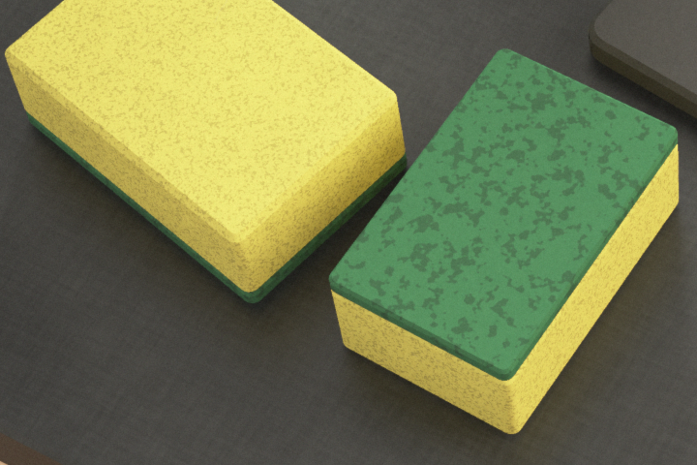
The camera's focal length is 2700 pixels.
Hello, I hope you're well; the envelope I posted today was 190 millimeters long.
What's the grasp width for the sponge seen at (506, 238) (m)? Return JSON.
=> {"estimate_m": 0.073}
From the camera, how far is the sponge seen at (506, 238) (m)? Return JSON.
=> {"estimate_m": 0.805}
